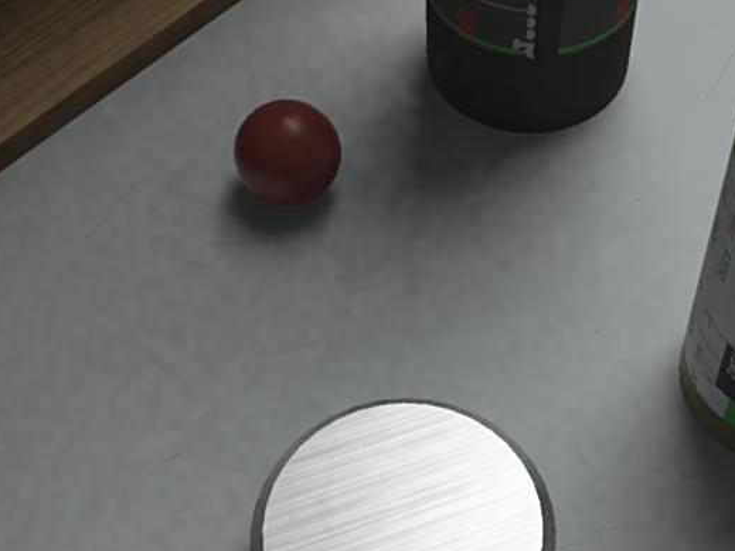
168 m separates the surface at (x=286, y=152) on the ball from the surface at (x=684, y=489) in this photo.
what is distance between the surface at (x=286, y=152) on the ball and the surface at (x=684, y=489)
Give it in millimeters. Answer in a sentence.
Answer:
About 168 millimetres, going by the photo. Is 168 m a typo?
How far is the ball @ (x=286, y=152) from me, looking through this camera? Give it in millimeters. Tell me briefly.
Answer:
483 millimetres or so.
